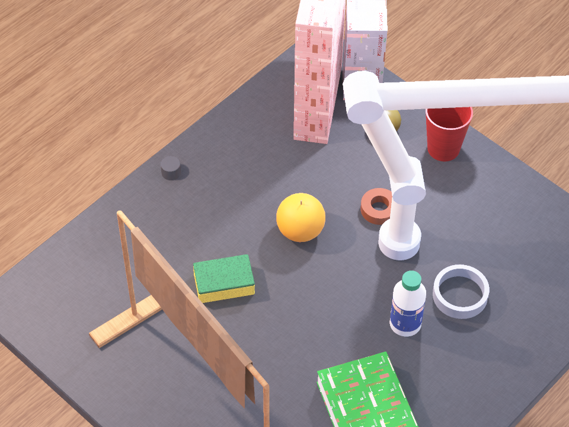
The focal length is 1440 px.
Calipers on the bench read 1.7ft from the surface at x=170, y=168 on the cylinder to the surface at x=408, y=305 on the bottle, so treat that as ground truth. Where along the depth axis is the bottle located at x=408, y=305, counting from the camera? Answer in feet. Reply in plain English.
It's 7.5ft away.
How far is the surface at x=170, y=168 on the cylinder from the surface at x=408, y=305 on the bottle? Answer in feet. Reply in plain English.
Using the given value, 1.7ft.
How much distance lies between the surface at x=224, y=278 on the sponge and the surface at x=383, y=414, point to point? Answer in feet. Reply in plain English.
I get 1.2ft.
